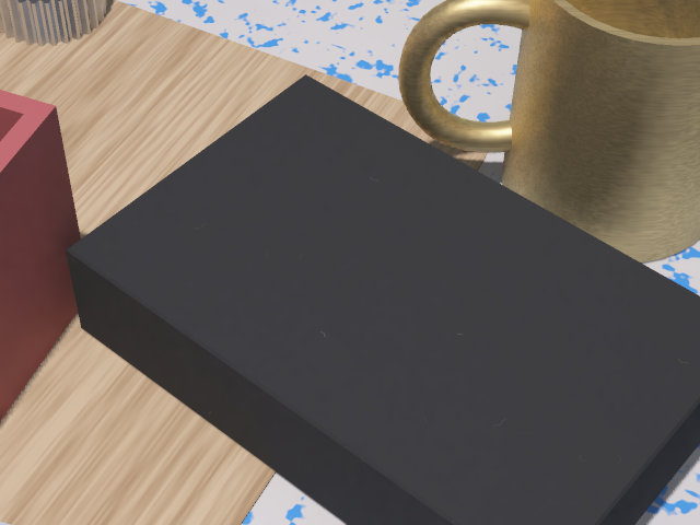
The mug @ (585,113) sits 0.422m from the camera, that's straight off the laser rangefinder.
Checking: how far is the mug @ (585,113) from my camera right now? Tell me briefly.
According to the information above, 0.422m.
